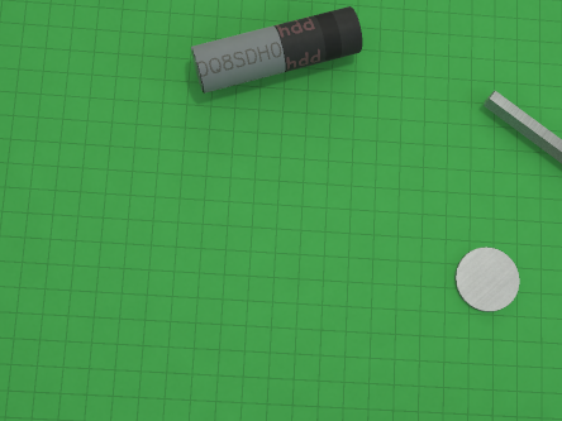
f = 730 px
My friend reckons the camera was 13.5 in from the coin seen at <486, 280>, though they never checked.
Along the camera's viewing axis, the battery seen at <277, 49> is 11.1 in out.
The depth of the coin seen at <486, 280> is 11.3 in.
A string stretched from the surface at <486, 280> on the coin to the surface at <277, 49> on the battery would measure 4.7 in.
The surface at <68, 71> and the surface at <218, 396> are 5.5 in apart.
